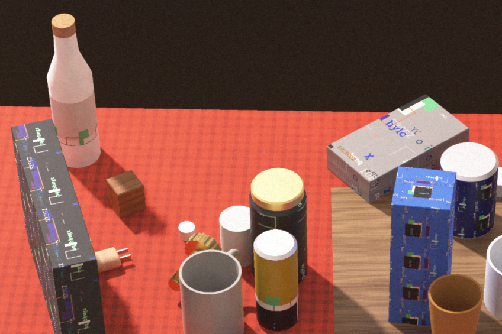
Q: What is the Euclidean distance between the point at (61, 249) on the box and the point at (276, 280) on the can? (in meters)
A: about 0.27 m
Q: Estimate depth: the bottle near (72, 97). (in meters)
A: about 2.67 m
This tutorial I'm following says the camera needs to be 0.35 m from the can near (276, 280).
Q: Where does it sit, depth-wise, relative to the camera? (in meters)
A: about 2.45 m
